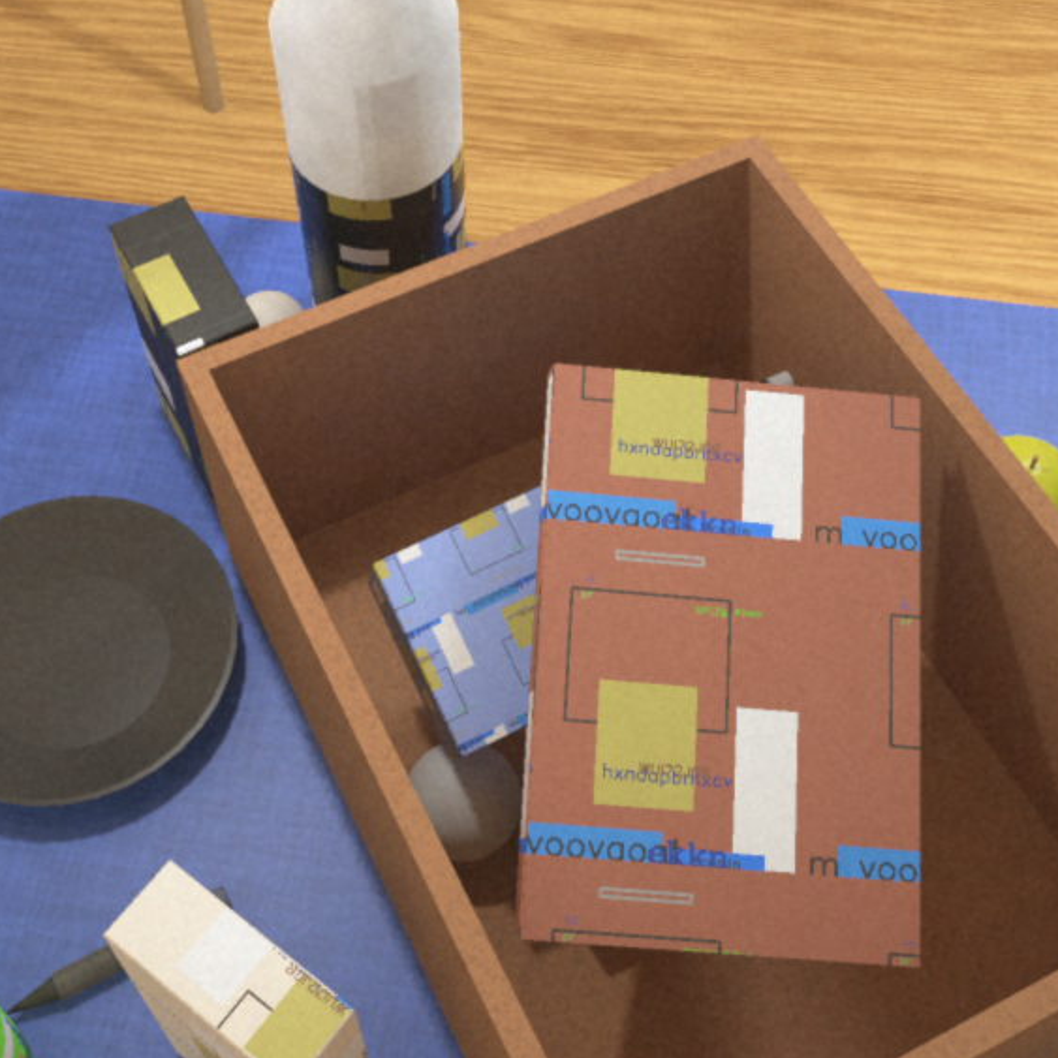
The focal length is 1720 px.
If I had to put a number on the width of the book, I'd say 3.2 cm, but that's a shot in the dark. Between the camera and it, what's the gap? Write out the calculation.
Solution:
True size ≈ 15.7 cm
Endpoints: (533, 653), (919, 676)
Size in the image = sqrt((919 - 533)^2 + (676 - 653)^2) = 387 px
Distance = focal length * true size / size in the image = 1720 * 15.7 / 387 = 69.8 cm
